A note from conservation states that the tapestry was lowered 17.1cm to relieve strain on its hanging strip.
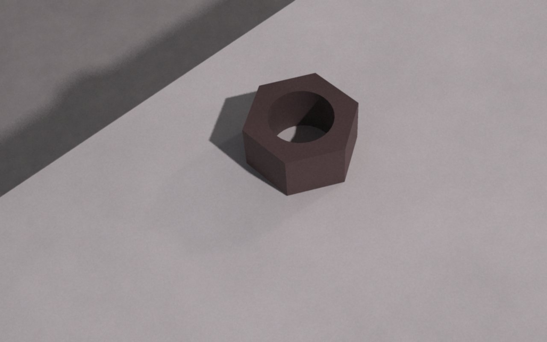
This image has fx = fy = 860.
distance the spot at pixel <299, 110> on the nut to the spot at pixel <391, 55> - 5.4cm.
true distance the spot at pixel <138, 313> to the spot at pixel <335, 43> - 14.4cm.
